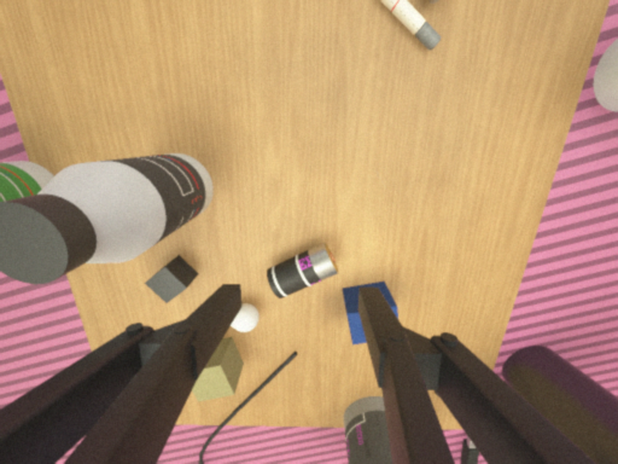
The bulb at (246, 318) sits 213 mm from the camera.
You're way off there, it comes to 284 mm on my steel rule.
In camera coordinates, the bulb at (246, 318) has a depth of 284 mm.
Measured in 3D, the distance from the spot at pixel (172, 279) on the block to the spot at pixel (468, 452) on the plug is 455 mm.
